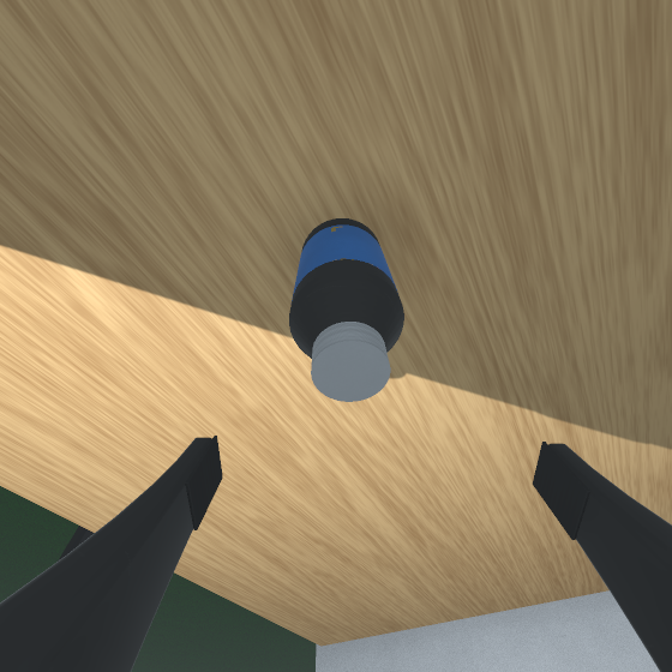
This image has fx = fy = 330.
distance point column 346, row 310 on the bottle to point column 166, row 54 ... 157 mm
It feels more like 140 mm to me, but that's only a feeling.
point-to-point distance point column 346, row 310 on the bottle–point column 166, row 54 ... 157 mm
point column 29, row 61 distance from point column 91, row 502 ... 411 mm
